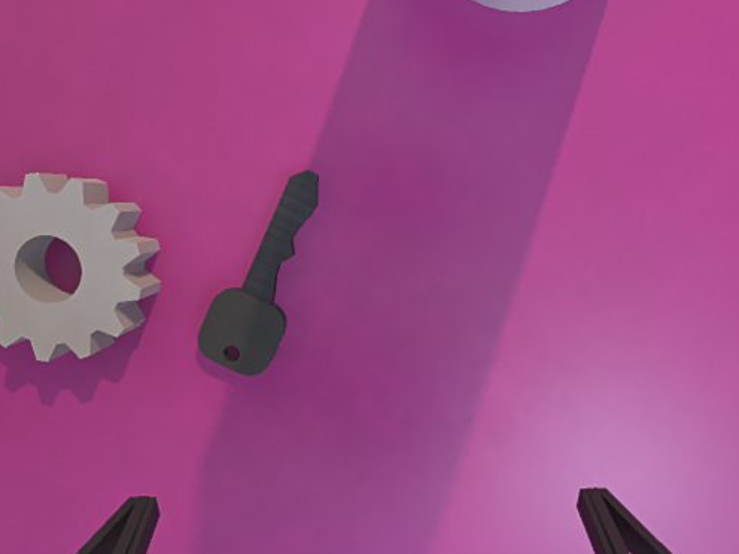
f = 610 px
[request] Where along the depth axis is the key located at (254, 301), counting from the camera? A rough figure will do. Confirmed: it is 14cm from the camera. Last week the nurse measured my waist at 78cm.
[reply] 14cm
